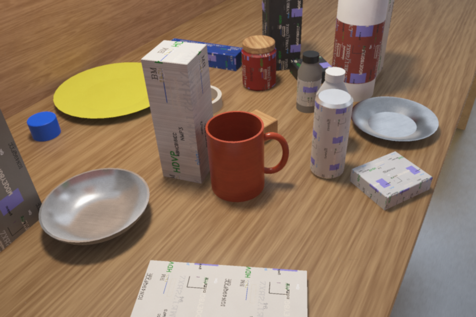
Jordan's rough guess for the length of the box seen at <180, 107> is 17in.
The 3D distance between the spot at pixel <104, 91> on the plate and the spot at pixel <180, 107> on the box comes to 15.7in.
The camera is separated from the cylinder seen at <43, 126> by 30.3in.
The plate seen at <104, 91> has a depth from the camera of 36.4in.
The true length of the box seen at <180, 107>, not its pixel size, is 8.4in.
